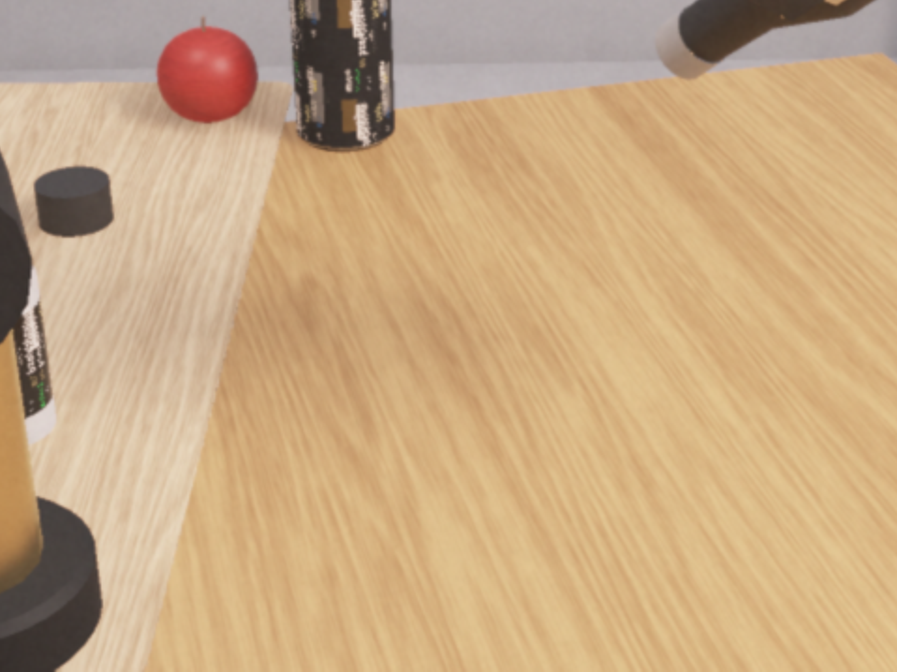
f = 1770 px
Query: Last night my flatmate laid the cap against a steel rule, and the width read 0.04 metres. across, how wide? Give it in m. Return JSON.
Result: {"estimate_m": 0.04}
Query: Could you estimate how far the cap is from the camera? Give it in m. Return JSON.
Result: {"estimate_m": 0.958}
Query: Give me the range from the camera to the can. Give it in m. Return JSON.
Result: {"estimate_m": 1.033}
